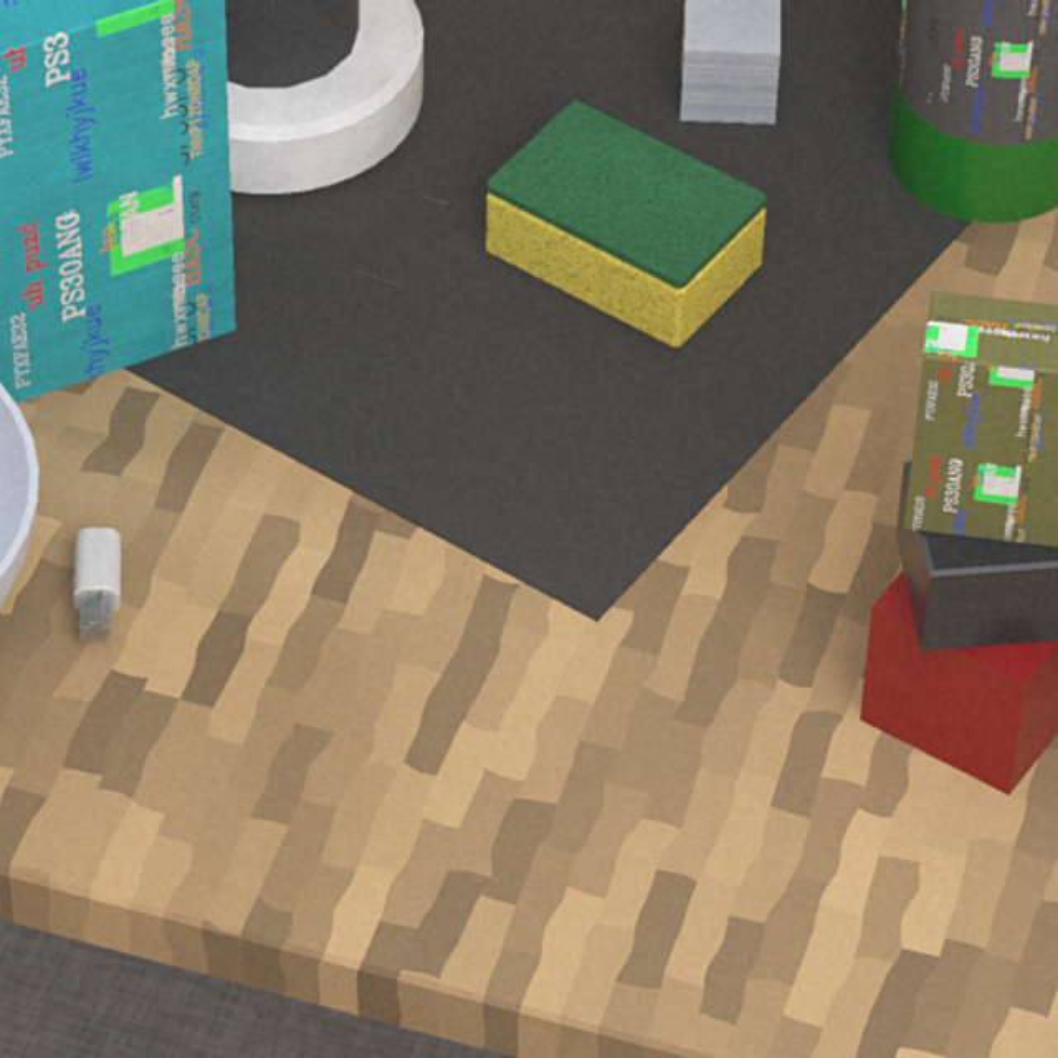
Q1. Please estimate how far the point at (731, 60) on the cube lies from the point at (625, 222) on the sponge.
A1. roughly 0.1m

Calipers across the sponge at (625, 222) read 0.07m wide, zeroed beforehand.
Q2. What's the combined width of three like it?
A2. It works out to 0.21m.

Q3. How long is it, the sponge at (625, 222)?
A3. 0.1m.

